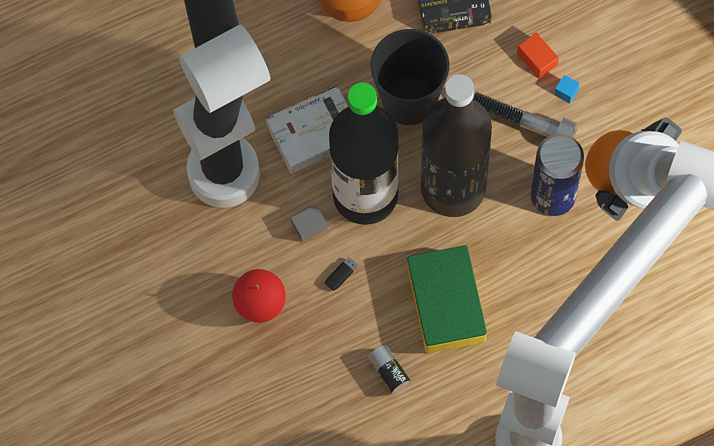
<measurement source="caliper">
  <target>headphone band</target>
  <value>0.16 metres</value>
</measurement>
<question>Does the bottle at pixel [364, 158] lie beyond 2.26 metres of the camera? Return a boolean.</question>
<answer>True</answer>
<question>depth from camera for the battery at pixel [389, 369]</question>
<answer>Roughly 2.83 metres</answer>
